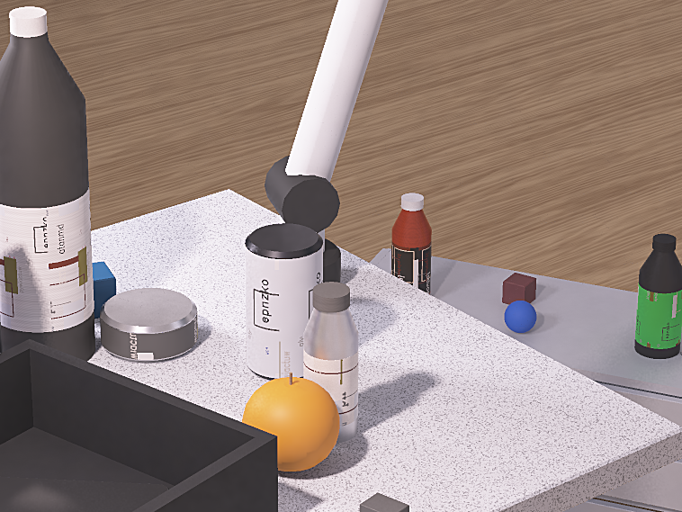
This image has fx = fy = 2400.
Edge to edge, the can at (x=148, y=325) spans 0.3 feet.
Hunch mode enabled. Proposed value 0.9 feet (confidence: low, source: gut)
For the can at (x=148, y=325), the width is 0.3 feet.
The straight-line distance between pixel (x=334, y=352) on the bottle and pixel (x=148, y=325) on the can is 0.7 feet.
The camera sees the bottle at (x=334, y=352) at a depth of 6.3 feet.
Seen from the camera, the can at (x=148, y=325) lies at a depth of 6.8 feet.
